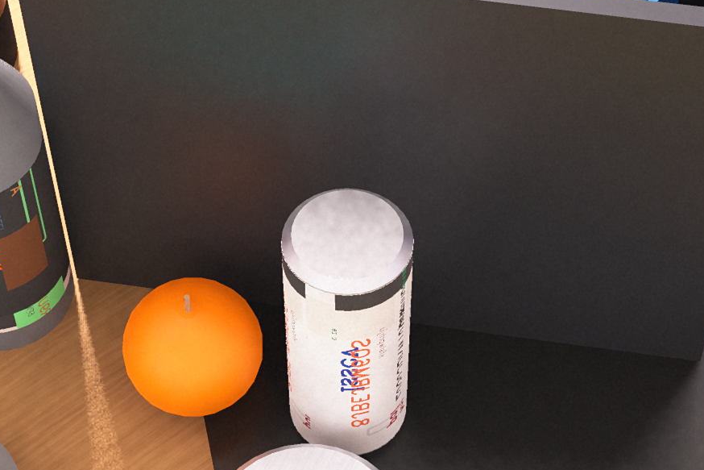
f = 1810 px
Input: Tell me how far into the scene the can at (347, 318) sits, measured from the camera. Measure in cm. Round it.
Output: 72
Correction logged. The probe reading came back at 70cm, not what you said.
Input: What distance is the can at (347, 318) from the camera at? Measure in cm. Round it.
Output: 70
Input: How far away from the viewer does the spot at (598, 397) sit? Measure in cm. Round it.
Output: 81
